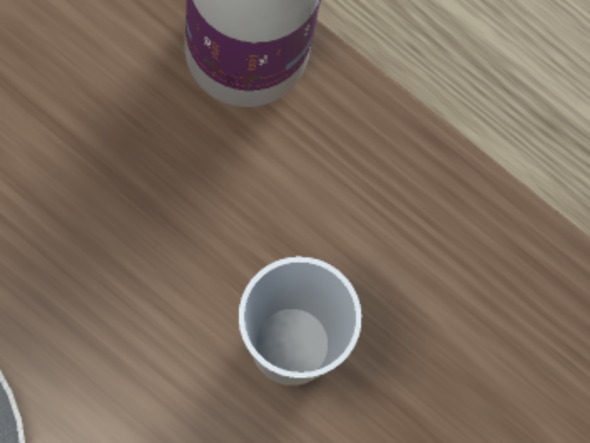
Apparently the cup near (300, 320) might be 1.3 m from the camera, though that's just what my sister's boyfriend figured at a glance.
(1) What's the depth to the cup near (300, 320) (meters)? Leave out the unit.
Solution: 1.79
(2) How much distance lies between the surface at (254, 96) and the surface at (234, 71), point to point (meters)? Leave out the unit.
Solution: 0.06
